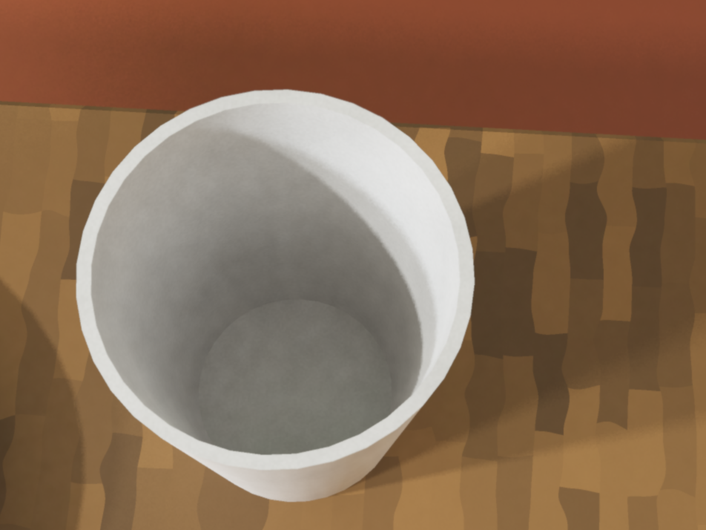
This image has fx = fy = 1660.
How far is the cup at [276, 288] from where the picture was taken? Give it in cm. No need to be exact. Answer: 44 cm
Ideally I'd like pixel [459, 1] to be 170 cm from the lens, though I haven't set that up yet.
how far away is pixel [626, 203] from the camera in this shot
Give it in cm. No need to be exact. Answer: 46 cm
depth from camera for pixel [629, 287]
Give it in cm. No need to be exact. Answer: 46 cm
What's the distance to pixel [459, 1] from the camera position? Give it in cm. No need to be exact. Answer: 121 cm
